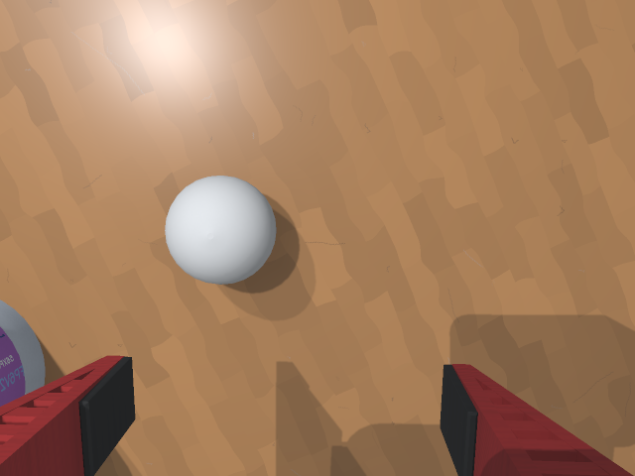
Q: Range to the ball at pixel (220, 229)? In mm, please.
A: 168 millimetres
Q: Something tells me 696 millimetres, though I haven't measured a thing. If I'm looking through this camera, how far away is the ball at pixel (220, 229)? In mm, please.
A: 168 millimetres
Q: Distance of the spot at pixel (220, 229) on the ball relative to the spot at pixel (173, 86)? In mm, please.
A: 72 millimetres
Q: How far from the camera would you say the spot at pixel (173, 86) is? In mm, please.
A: 202 millimetres
